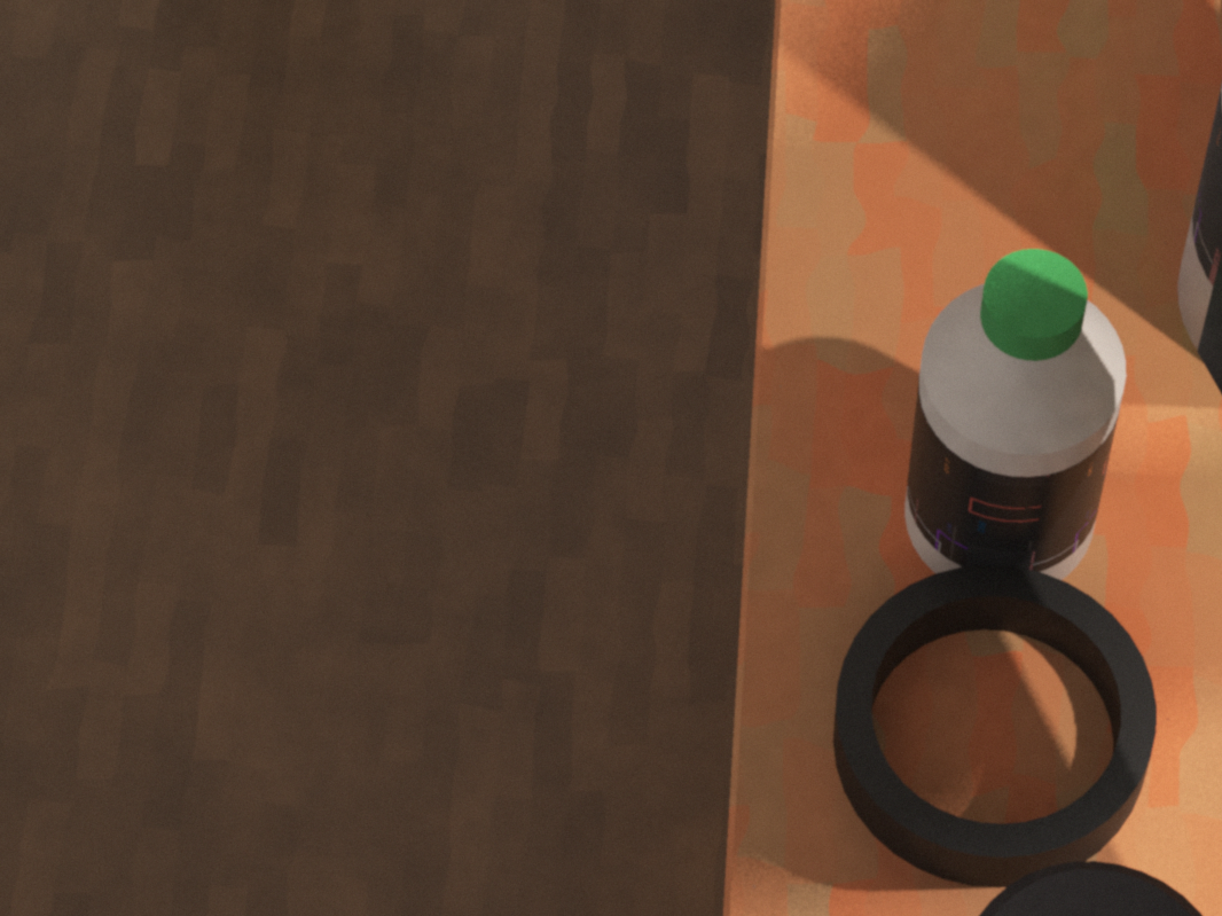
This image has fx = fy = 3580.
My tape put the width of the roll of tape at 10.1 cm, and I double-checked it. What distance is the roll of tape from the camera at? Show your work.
Actual span ~ 10.1 cm (from the question)
Endpoints: (837, 690), (1149, 762)
Apparent span = sqrt((1149 - 837)**2 + (762 - 690)**2) = 320 px
Depth = focal length * actual span / apparent span = 3580 * 10.1 / 320 = 113.0 cm
